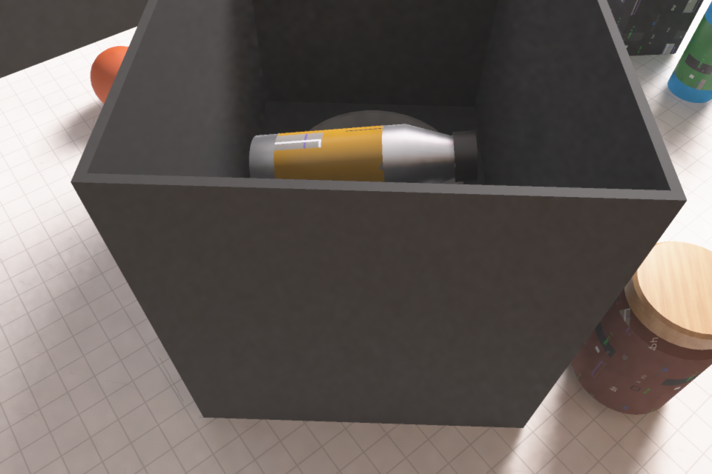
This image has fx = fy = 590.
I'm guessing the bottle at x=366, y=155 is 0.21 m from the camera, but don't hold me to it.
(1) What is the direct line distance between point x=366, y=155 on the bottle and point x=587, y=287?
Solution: They're about 0.151 m apart.
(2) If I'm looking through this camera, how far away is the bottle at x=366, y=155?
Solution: Somewhere near 0.338 m.
